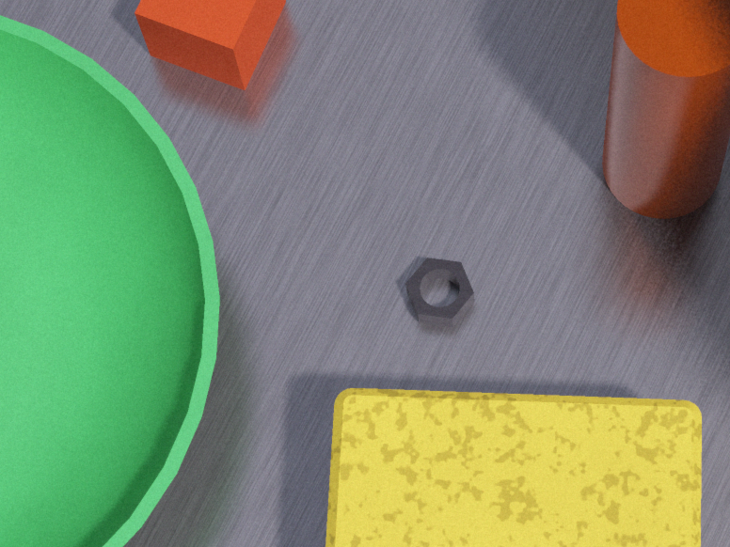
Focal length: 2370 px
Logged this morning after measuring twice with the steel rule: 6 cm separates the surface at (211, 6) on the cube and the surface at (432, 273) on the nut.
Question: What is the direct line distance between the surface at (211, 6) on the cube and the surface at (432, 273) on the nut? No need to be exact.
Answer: 6 cm

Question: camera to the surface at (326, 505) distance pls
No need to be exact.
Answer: 40 cm

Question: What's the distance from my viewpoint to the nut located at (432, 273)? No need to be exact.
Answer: 41 cm

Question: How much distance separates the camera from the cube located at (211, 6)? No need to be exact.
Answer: 41 cm

